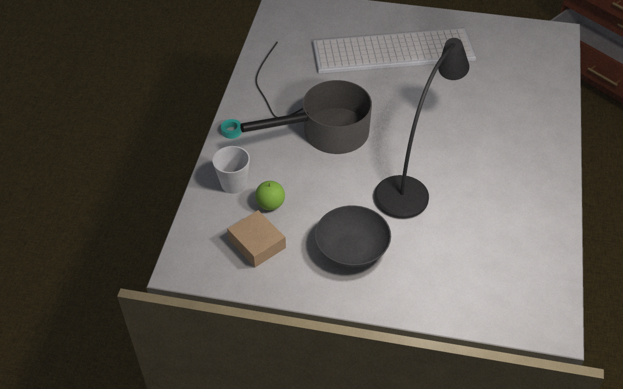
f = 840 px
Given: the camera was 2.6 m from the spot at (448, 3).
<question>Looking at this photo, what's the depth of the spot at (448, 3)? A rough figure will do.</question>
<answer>2.6 m</answer>
